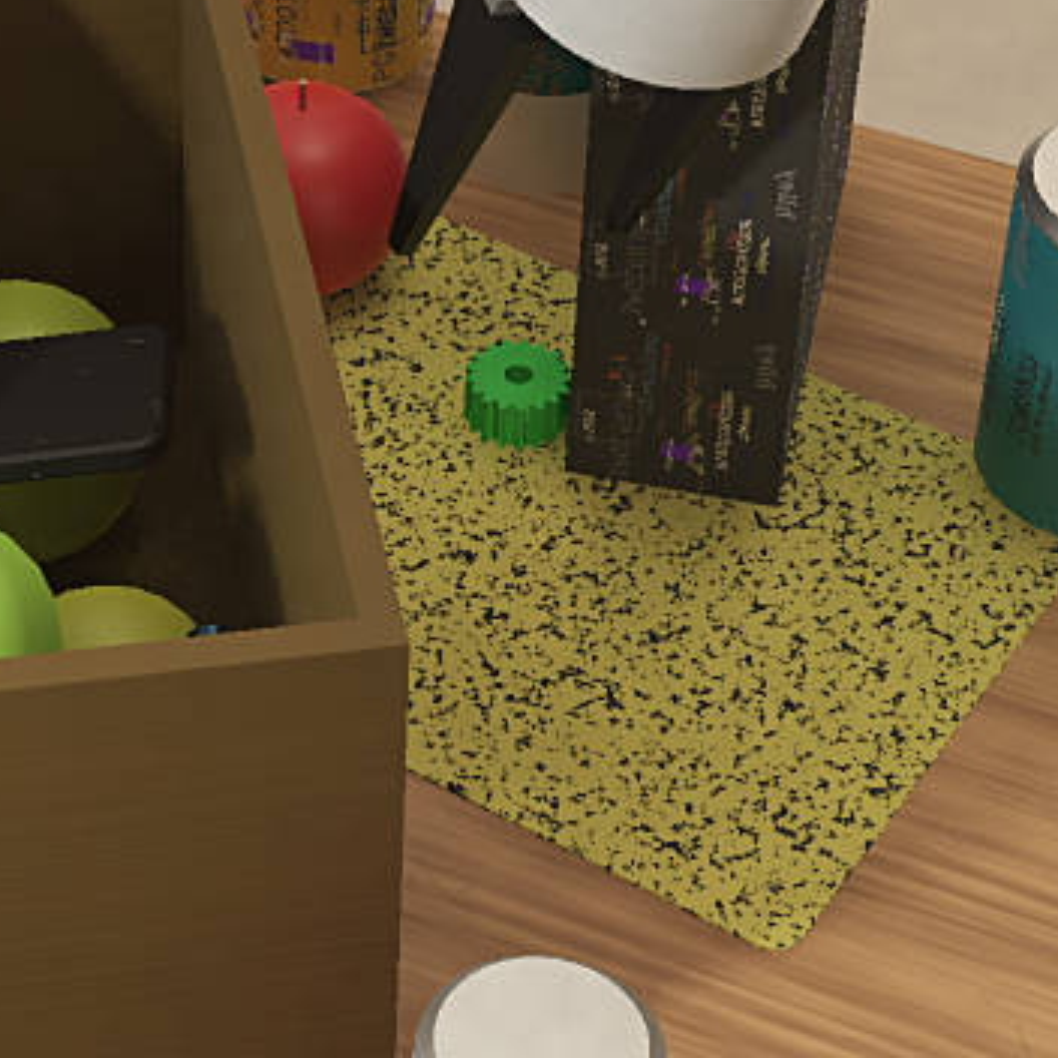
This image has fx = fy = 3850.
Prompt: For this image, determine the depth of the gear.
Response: 113.1cm

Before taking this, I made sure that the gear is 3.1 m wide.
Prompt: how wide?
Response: About 3.1cm, going by the photo. Is 3.1 m a typo?

